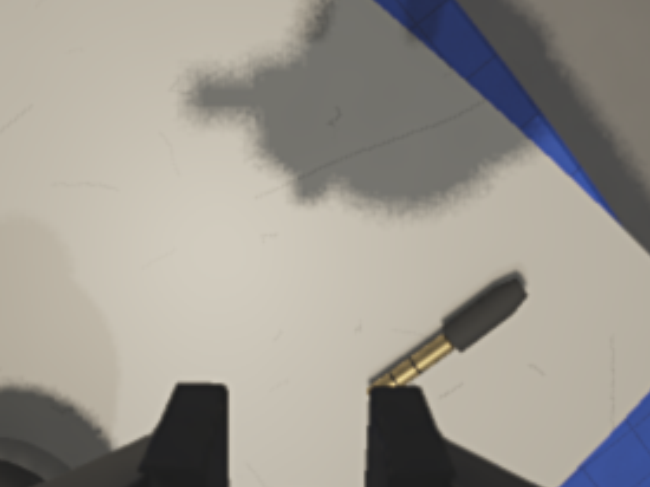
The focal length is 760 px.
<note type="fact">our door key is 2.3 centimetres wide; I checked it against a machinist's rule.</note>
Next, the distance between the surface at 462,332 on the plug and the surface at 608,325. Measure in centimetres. 5.2 centimetres
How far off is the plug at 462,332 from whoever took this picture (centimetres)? 22.2 centimetres
